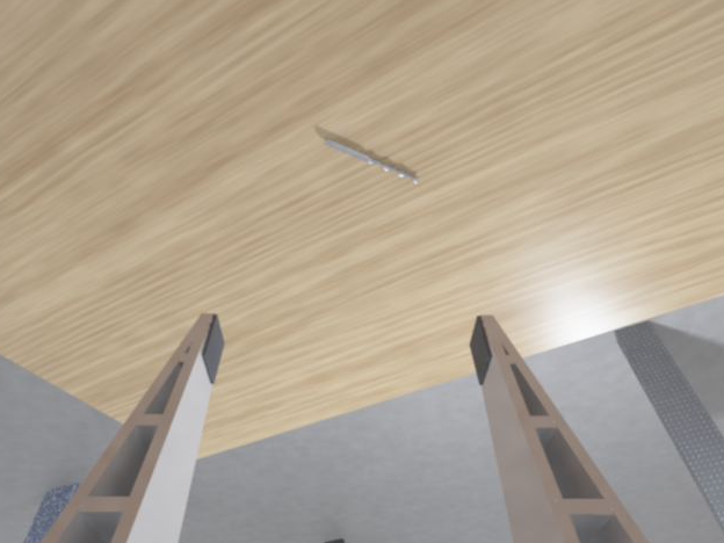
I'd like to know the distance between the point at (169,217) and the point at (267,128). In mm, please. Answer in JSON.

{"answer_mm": 106}

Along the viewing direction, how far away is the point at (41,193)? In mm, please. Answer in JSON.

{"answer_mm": 323}

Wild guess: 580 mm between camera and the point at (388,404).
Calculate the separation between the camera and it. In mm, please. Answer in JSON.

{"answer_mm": 1781}

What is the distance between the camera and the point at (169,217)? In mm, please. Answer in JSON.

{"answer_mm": 342}

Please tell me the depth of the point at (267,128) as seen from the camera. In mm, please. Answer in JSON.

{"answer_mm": 298}

